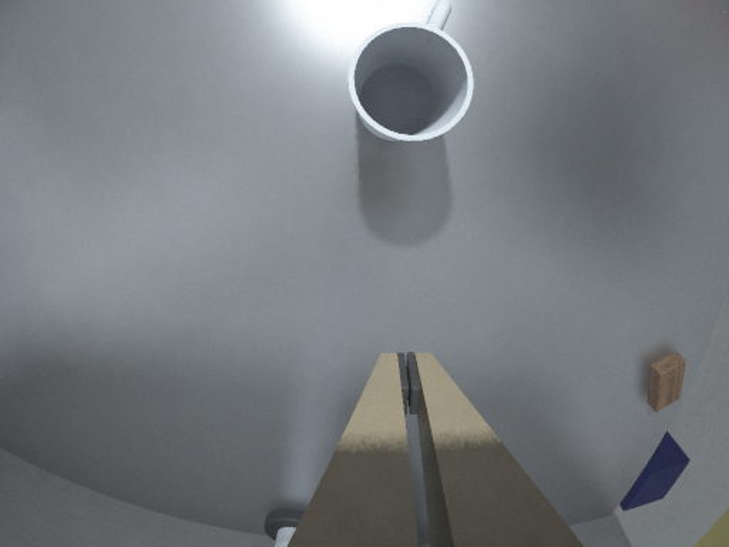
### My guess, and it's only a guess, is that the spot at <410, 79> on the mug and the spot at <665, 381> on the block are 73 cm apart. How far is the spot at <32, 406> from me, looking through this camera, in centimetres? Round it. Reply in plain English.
Measured from the camera, the spot at <32, 406> is 42 cm away.

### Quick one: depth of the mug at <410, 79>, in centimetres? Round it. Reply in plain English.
The mug at <410, 79> sits 27 cm from the camera.

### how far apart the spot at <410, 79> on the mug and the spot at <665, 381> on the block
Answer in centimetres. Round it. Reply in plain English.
The distance from the spot at <410, 79> on the mug to the spot at <665, 381> on the block is 45 cm.

